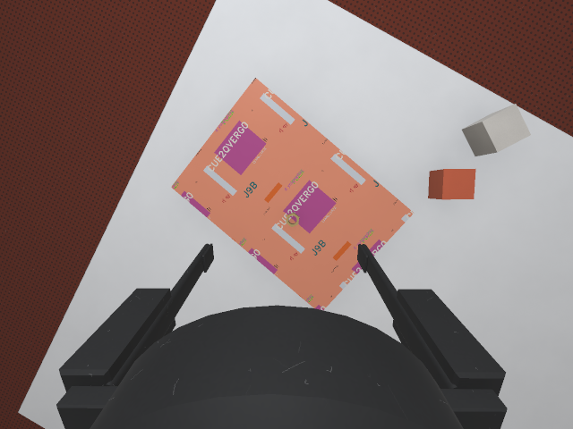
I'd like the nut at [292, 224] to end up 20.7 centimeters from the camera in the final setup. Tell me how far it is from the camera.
26.5 centimeters.
